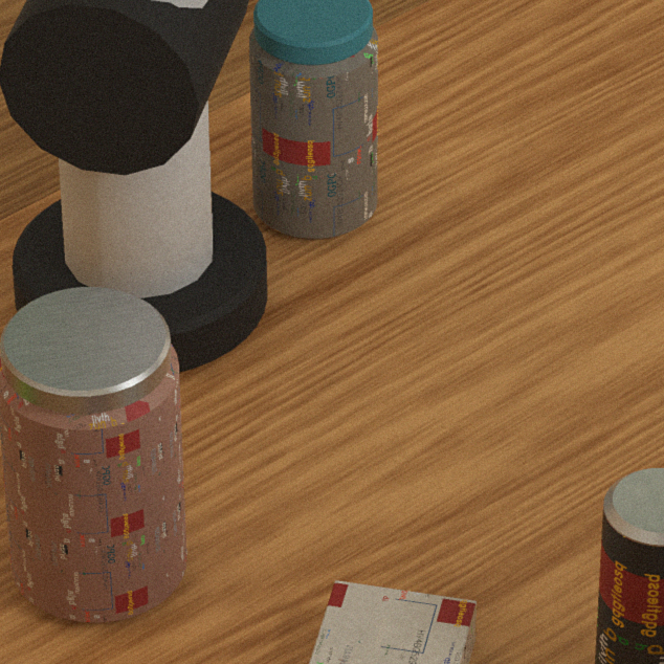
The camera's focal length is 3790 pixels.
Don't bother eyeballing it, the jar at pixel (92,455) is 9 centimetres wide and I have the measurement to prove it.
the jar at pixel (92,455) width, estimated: 9 centimetres
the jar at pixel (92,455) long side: 17 centimetres
